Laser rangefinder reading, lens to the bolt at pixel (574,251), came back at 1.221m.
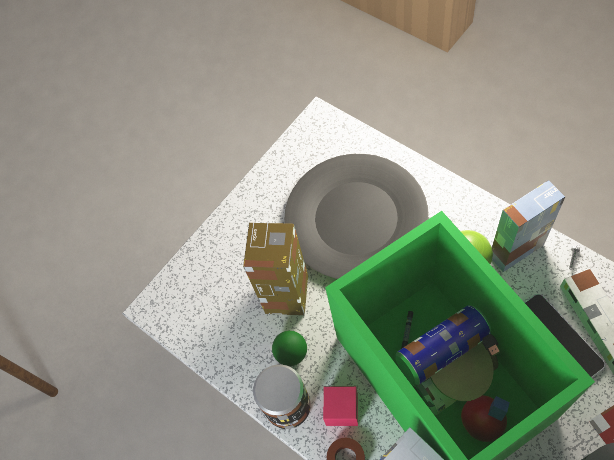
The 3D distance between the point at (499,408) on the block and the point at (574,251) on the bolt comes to 0.347m.
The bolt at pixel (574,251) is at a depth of 1.221m.
